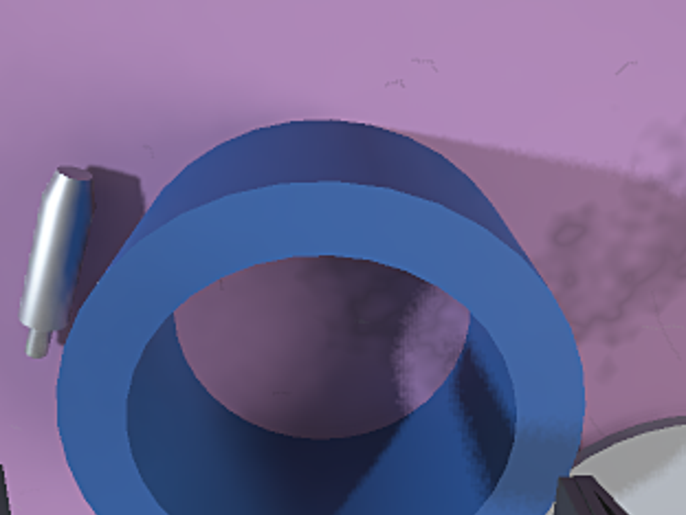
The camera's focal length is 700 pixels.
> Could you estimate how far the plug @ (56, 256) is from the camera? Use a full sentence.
The plug @ (56, 256) sits 6.3 inches from the camera.
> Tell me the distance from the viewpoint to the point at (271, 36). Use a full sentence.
Along the camera's viewing axis, the point at (271, 36) is 6 inches out.
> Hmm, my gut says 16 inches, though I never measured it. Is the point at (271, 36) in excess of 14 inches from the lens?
no
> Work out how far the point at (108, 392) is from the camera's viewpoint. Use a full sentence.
The point at (108, 392) is at a depth of 5.2 inches.
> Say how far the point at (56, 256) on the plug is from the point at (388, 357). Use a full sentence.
The 3D distance between the point at (56, 256) on the plug and the point at (388, 357) comes to 3.4 inches.
